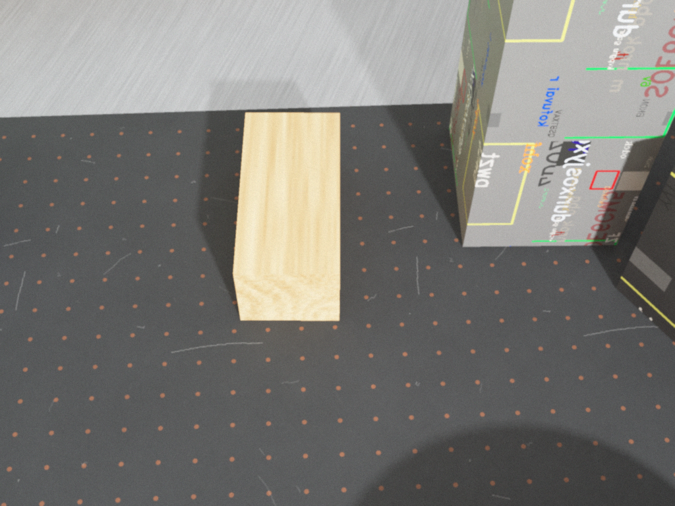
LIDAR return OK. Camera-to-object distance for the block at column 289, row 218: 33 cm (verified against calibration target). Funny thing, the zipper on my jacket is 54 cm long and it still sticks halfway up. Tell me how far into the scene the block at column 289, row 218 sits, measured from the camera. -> 33 cm
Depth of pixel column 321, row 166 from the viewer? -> 34.4 cm
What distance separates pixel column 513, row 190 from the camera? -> 33.2 cm
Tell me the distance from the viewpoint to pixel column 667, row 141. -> 39.4 cm
